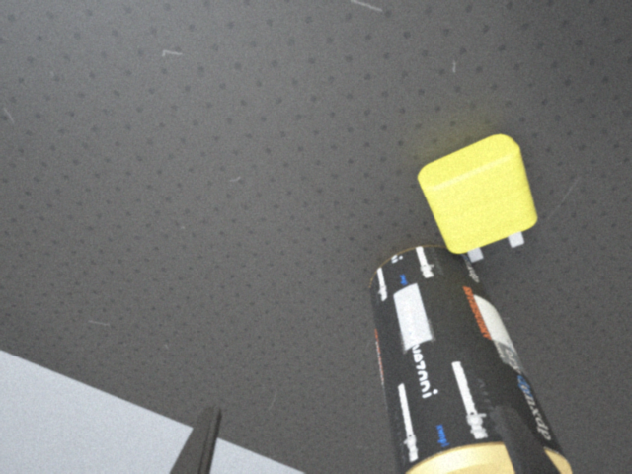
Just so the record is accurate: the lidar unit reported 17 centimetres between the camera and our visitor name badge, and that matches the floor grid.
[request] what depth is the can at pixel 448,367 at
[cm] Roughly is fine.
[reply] 17 centimetres
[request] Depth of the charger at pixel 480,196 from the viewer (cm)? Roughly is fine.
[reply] 19 centimetres
